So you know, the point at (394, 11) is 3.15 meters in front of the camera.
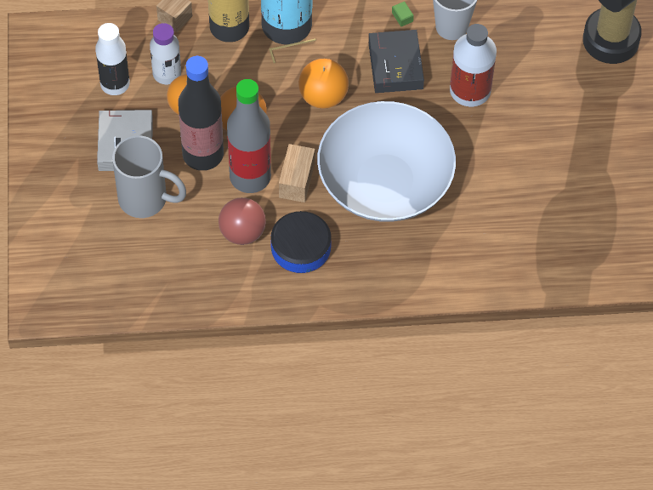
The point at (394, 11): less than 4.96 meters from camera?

yep

